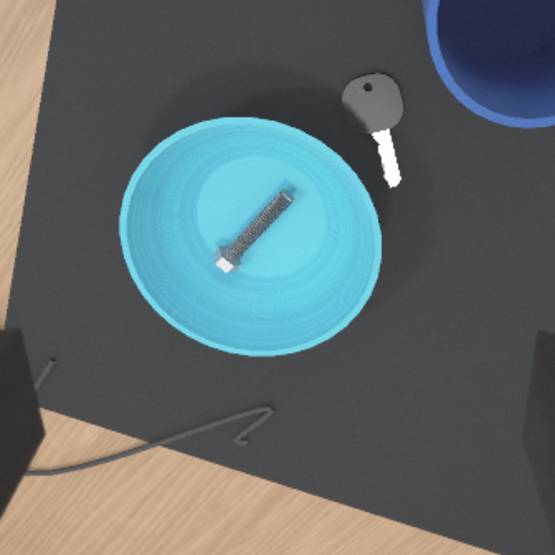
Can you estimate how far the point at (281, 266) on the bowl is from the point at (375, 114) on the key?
About 9 cm

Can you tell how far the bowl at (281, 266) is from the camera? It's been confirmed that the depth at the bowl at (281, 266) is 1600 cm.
Roughly 37.7 cm. The 1600 cm figure must have the wrong number or unit.

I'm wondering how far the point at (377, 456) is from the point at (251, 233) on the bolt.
About 15.8 cm

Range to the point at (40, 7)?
About 34 cm

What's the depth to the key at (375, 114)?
About 33.5 cm

